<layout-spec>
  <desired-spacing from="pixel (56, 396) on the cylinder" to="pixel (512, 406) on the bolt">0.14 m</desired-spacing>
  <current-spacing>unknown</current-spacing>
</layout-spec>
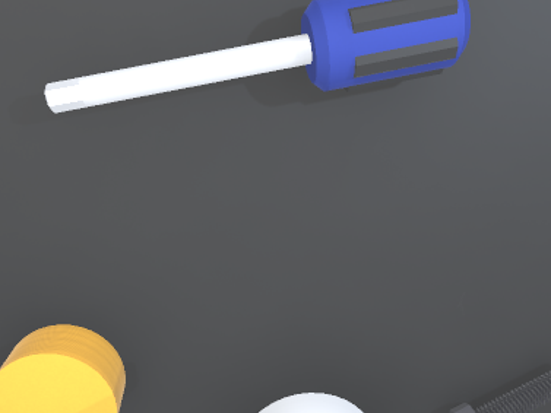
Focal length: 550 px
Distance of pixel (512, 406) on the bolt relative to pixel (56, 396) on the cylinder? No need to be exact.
about 0.16 m
